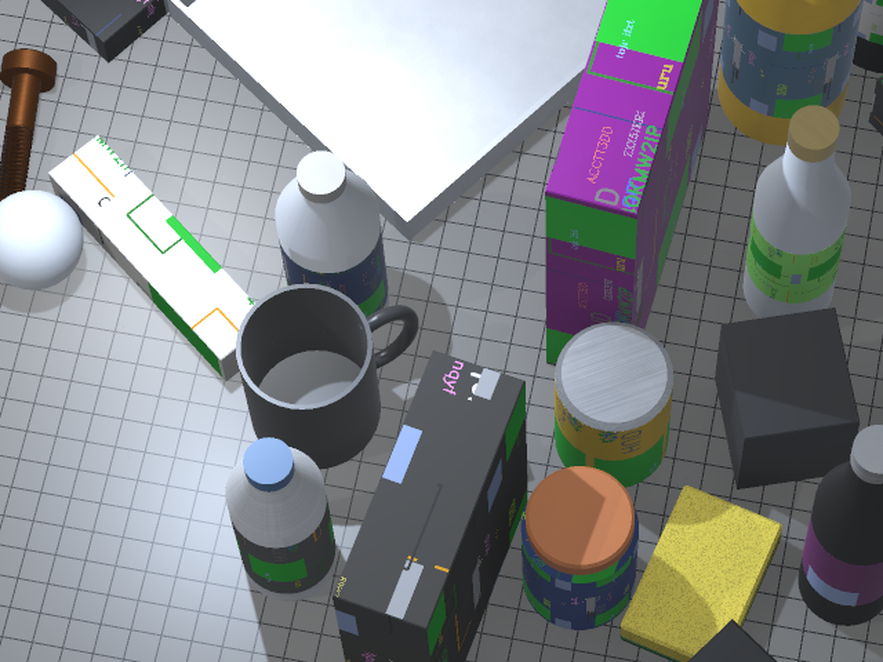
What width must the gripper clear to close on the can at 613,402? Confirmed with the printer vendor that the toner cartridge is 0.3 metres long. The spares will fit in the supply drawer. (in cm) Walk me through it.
Depth ~ 195.6 cm
Edges: (555, 404), (671, 404)
Apparent size = 671 - 555 = 116 px
Focal length ~ 3140 px
Physical size = depth * apparent size / focal length = 195.6 * 116 / 3140 = 7.2 cm
